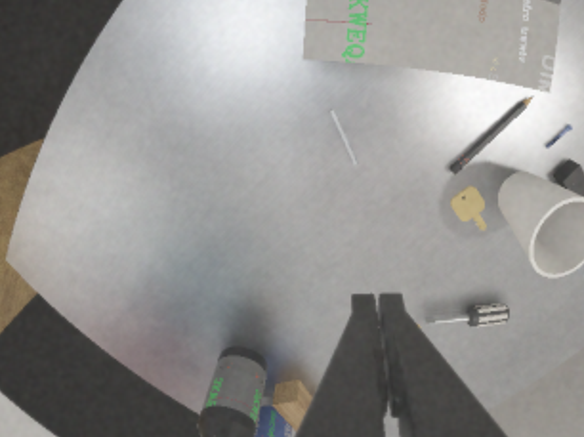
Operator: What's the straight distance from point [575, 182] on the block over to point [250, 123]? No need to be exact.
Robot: Approximately 11 in
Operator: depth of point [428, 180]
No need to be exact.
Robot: Approximately 11 in
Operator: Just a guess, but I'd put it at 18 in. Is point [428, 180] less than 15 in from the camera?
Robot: Yes
